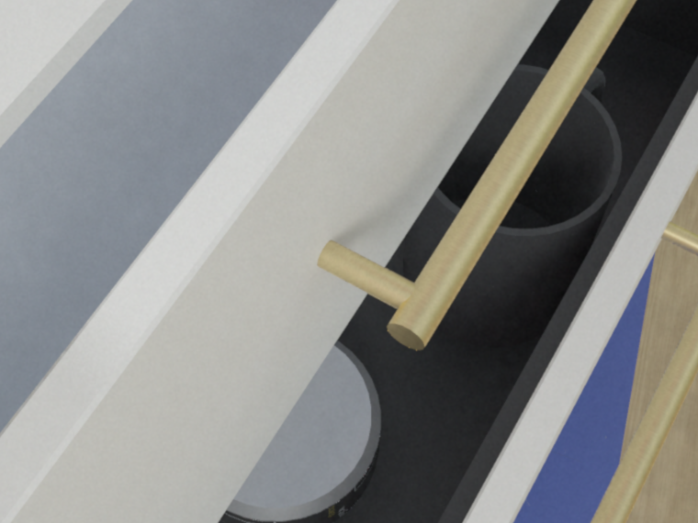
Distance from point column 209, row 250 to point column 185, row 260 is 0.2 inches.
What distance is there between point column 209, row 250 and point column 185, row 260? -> 0.2 inches.
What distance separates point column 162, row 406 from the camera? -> 9.2 inches.
